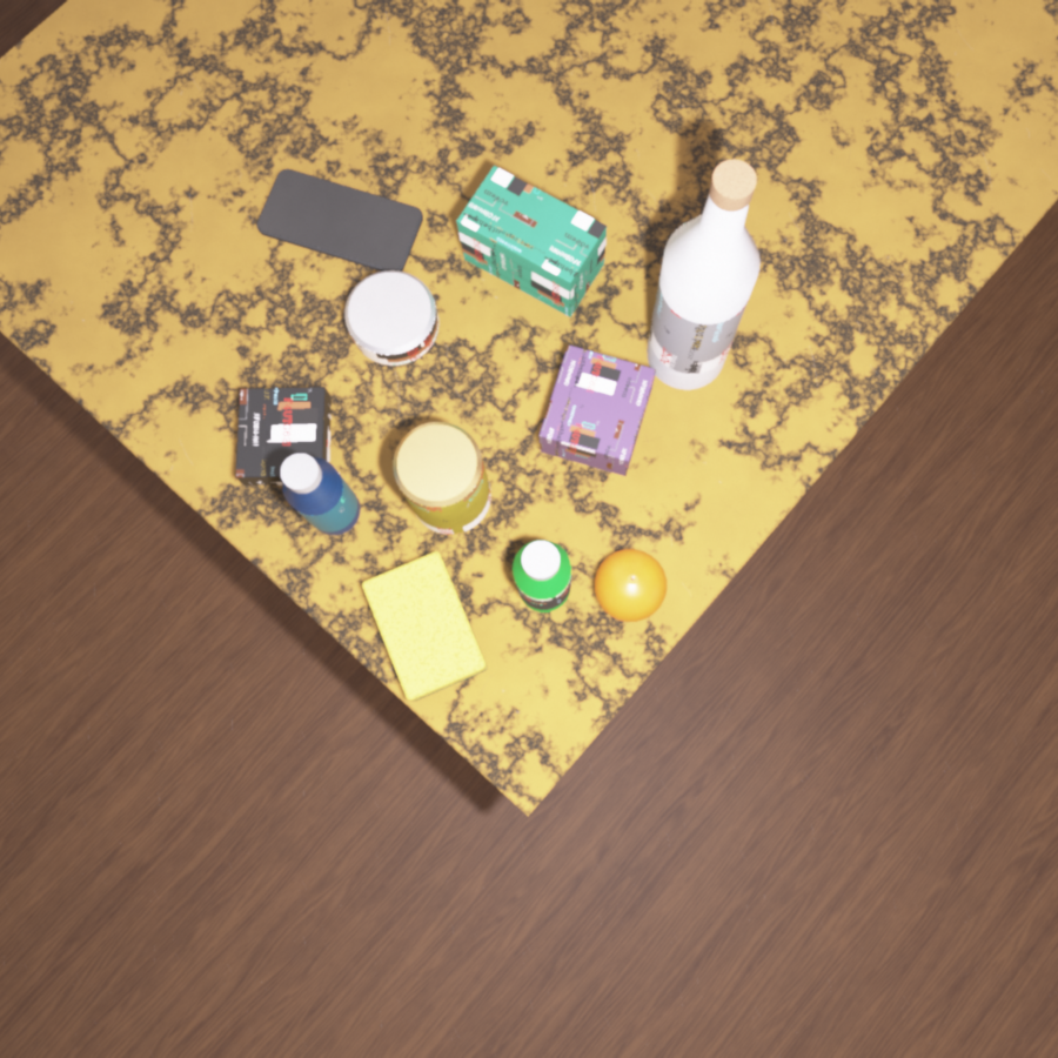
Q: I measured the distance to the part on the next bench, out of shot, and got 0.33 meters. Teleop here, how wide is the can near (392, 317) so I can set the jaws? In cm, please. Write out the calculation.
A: Distance from the camera ≈ 96.5 cm
Opposite edges: (352, 337), (433, 297)
Apparent span = √((433 - 352)² + (337 - 297)²) = 90 px
Focal length ≈ 1030 px
Real span = distance from the camera × apparent span / focal length = 96.5 × 90 / 1030 = 8.4 cm
